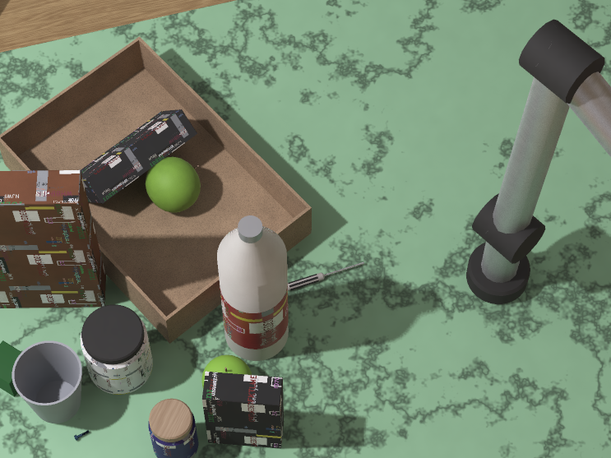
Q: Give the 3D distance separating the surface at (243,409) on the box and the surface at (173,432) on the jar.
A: 0.1 metres.
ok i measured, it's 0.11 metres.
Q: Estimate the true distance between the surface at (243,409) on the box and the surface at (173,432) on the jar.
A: 0.11 metres.
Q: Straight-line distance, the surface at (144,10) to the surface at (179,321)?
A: 1.34 metres.
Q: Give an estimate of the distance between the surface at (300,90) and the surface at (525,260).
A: 0.49 metres.
